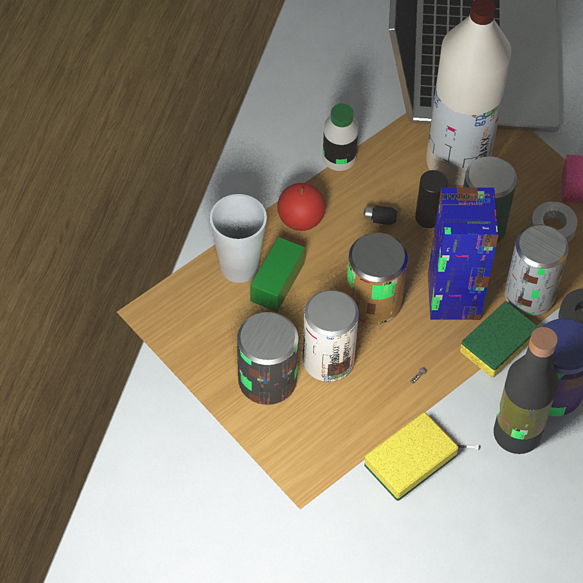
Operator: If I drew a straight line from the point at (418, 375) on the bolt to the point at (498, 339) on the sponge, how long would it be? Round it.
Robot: 11cm.
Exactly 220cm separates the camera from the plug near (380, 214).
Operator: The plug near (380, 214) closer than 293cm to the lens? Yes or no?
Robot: Yes.
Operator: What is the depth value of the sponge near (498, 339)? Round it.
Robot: 210cm.
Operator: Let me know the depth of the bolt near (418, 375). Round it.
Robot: 209cm.
